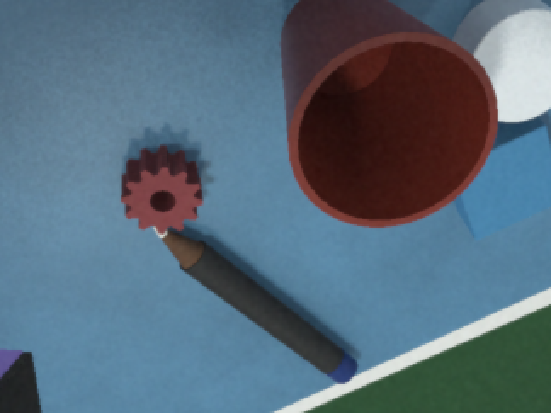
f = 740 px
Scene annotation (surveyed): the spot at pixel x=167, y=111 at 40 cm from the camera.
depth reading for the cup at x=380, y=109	38.4 cm.
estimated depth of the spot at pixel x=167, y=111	40 cm.
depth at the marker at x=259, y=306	45.6 cm.
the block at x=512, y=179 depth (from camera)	41.5 cm.
